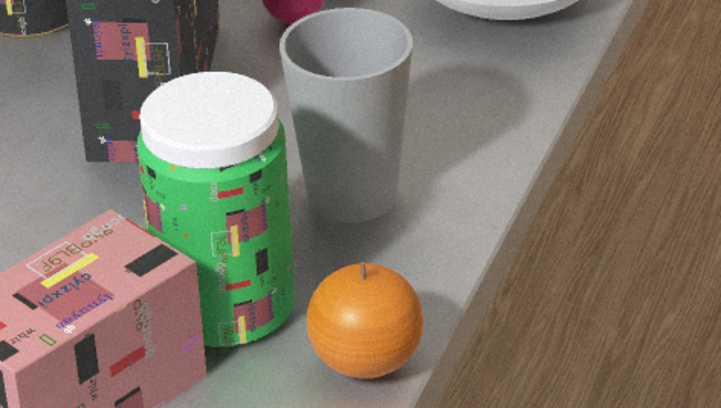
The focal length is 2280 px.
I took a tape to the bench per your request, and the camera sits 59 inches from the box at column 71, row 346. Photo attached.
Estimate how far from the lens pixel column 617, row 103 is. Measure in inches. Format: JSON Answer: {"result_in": 131.6}
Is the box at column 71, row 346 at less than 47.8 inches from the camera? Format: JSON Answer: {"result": false}
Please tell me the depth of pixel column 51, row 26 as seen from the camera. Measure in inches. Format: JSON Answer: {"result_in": 77.9}
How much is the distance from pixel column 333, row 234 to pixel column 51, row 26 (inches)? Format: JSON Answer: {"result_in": 15.1}
